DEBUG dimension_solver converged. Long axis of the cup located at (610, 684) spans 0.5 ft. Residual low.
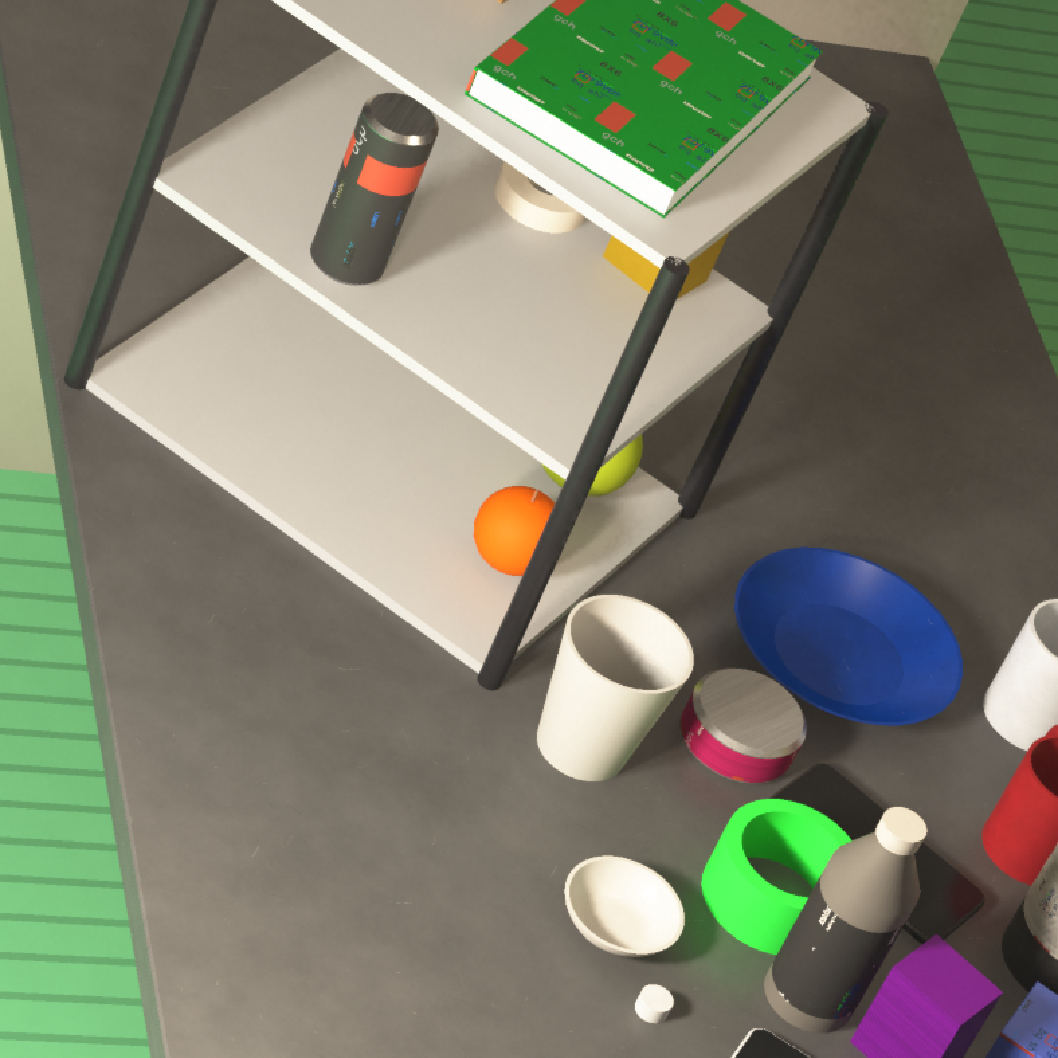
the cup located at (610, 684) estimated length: 0.5 ft.
